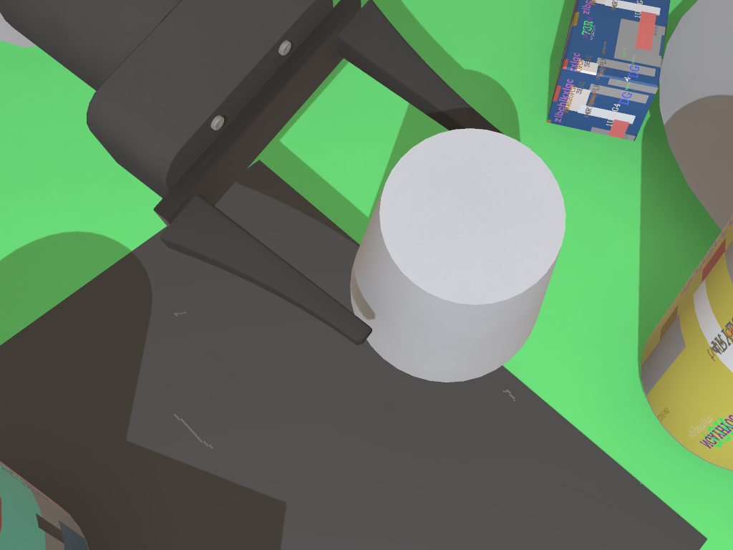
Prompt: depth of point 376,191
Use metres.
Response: Around 0.367 metres.

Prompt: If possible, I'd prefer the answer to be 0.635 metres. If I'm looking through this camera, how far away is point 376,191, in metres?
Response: 0.367 metres, roughly.

